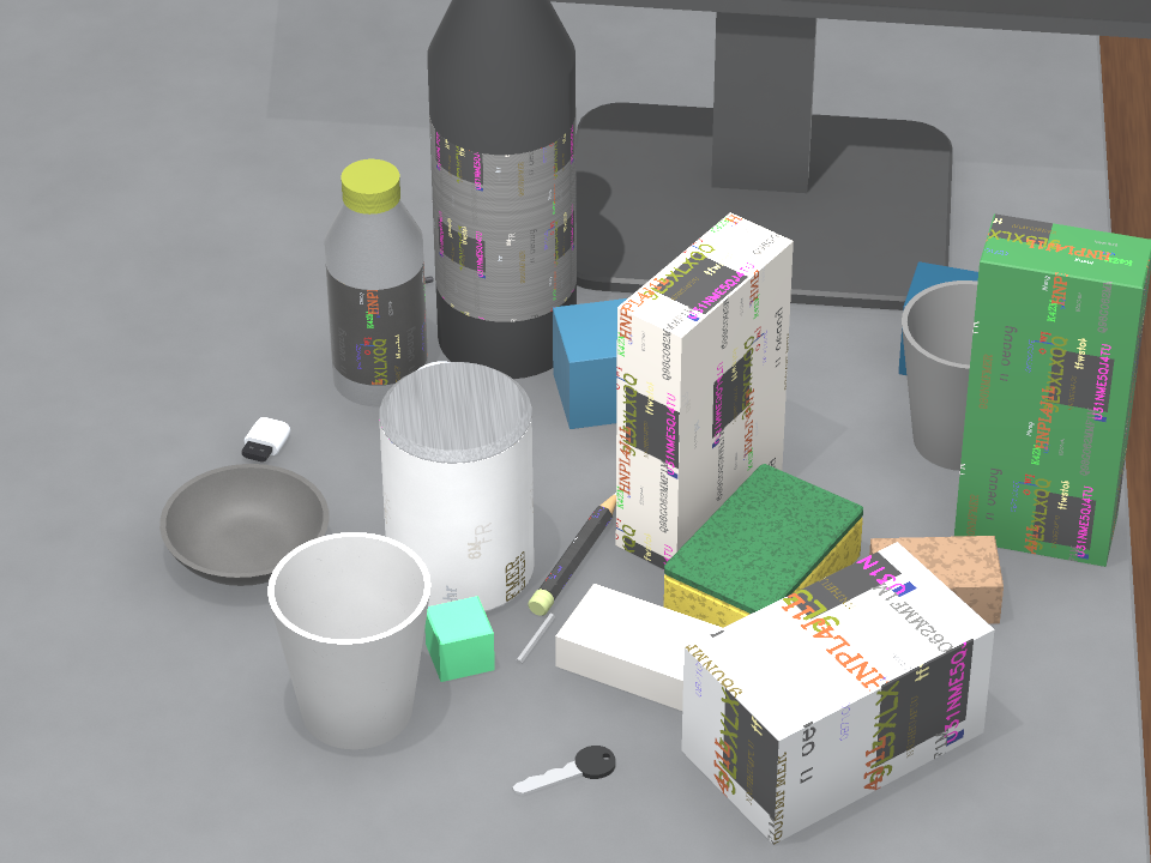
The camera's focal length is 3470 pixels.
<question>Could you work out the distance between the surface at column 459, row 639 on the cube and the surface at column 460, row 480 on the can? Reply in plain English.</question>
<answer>Estimated: 0.08 m.</answer>
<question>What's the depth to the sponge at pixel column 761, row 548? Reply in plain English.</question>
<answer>It's about 1.73 m away.</answer>
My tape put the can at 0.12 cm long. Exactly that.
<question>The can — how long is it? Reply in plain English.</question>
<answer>Roughly 0.12 m. The 0.12 cm figure must have the wrong number or unit.</answer>
